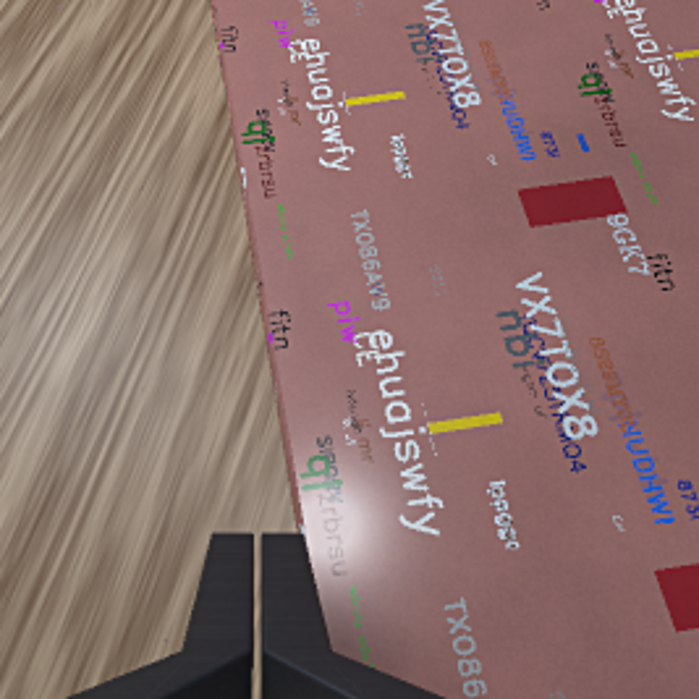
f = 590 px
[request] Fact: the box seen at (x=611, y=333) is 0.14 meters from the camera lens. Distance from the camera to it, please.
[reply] 0.14 meters
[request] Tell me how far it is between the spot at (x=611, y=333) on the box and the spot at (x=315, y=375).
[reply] about 0.066 meters
